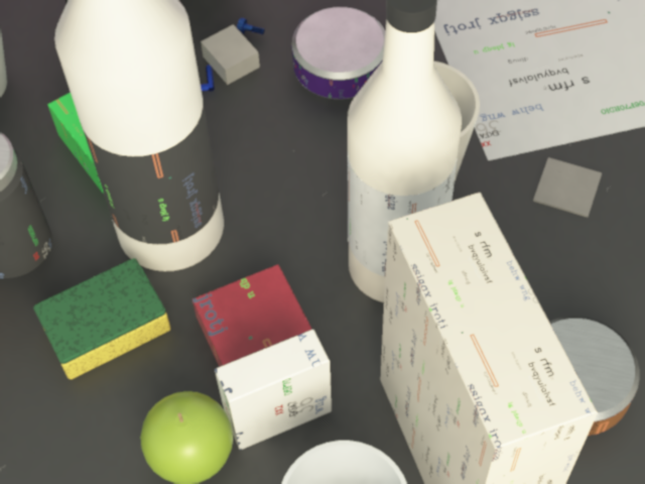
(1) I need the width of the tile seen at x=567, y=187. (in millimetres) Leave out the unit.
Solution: 45
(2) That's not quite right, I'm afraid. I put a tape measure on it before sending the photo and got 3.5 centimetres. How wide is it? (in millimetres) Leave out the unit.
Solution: 35
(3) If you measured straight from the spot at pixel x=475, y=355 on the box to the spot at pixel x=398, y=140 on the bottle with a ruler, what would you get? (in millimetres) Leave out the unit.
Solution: 131
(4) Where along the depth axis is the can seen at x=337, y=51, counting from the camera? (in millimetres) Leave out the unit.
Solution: 772
